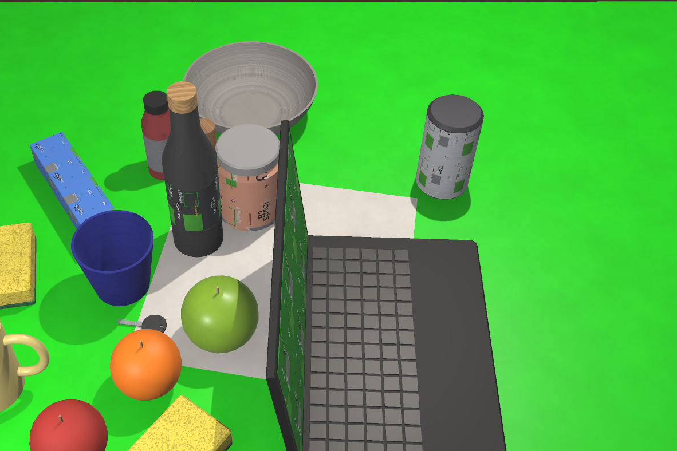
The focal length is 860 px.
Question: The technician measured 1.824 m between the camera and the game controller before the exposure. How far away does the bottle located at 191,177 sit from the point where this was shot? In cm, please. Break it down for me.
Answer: Physical size ≈ 5.8 cm
Edge pixels: (163, 173), (217, 165)
Apparent size = √((217 - 163)² + (173 - 165)²) = 55 px
Depth = focal length · physical size / apparent size = 860 · 5.8 / 55 = 90.7 cm
